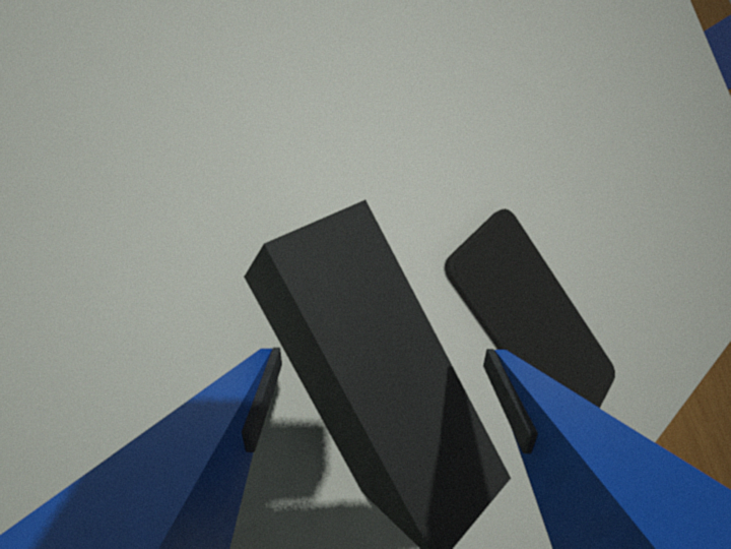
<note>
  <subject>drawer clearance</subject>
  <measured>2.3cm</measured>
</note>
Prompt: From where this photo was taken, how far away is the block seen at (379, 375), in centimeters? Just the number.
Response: 11.9

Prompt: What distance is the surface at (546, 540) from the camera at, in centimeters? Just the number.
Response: 21.6

